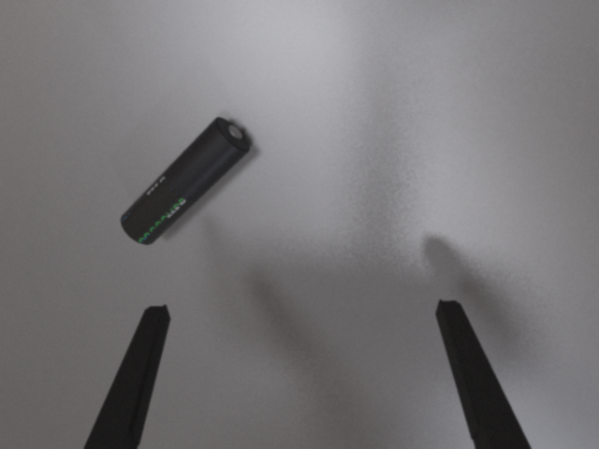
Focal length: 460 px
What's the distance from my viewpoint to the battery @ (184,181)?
144 mm
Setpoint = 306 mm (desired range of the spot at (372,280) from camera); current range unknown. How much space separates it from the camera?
155 mm
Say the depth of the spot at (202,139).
140 mm
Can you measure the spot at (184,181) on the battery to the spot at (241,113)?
28 mm
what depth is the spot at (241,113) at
148 mm
